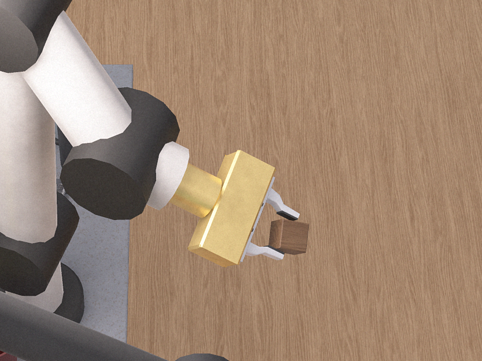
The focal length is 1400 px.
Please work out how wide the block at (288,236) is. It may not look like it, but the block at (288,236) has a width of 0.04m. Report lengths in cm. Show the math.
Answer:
Physical span = 4.0 cm (your figure)
So the width is 4.0 cm.
